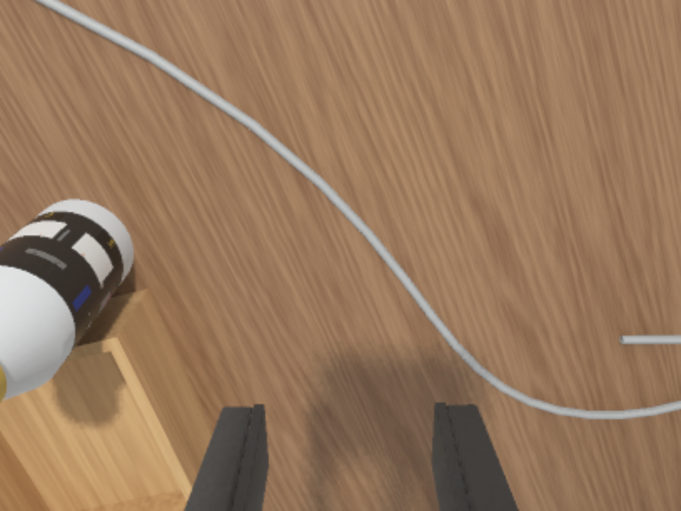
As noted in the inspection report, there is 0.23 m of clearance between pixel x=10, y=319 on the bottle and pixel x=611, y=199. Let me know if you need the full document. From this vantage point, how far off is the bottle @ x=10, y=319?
about 0.202 m
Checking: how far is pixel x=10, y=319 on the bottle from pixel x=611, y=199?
0.23 m
